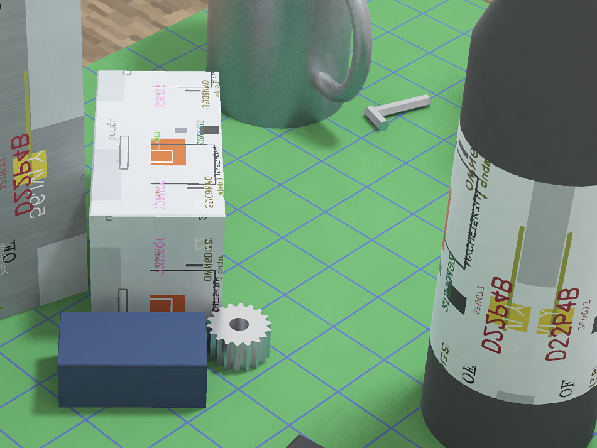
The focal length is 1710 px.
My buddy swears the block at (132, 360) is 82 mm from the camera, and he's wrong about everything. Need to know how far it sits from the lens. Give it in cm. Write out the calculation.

Physical size ≈ 6.4 cm
Edges: (57, 360), (207, 360)
Size in pixels = 207 − 57 = 150 px
Depth = focal length × physical size ÷ size in pixels = 1710 × 6.4 ÷ 150 = 73.0 cm
